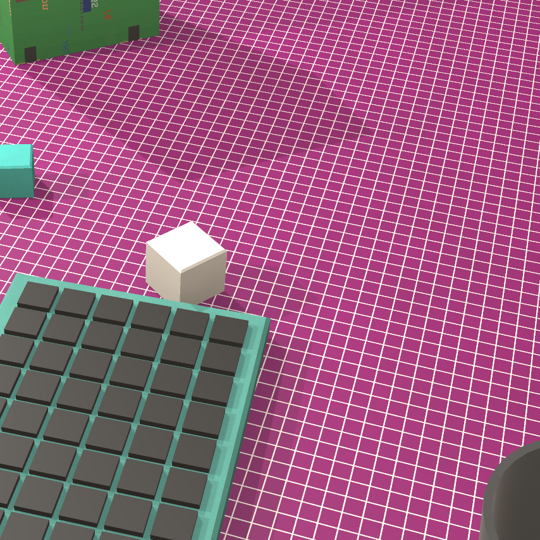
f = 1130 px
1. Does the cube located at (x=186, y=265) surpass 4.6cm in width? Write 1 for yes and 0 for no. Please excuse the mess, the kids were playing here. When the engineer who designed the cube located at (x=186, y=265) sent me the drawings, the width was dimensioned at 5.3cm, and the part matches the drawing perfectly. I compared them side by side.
1.
